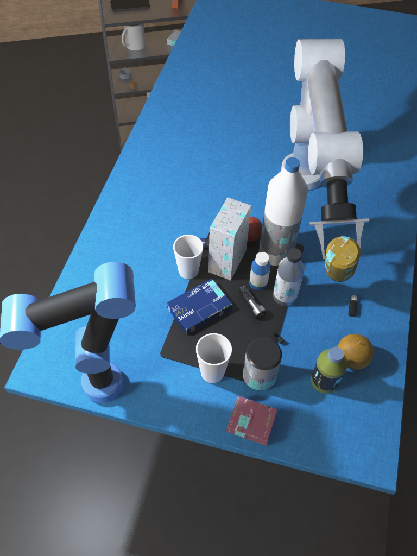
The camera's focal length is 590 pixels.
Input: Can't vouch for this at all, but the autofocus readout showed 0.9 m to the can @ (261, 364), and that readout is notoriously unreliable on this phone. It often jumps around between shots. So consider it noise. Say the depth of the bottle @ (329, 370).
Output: approx. 1.202 m
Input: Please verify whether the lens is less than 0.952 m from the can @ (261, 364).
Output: no
